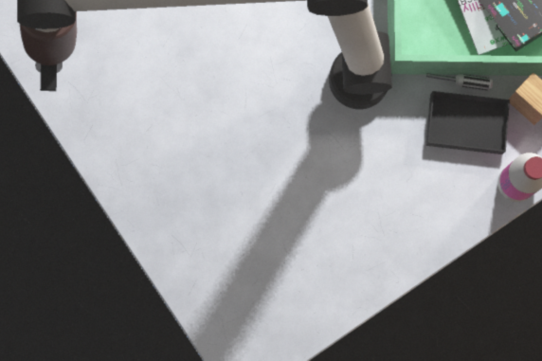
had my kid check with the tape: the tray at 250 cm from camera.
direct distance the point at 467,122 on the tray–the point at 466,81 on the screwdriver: 7 cm.
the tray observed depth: 250 cm.
